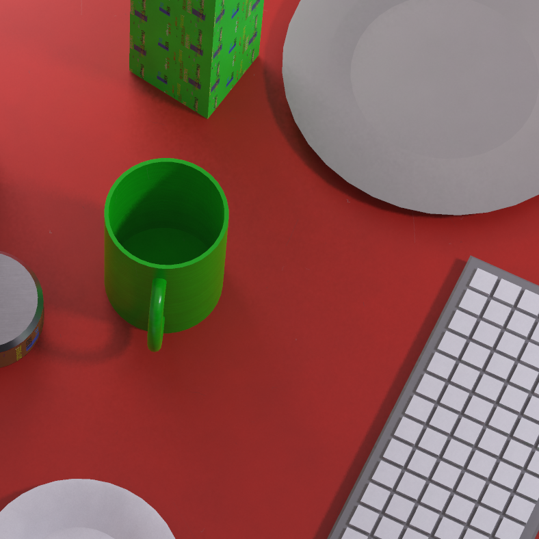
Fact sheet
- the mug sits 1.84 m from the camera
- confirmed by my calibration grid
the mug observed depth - 1.84 m
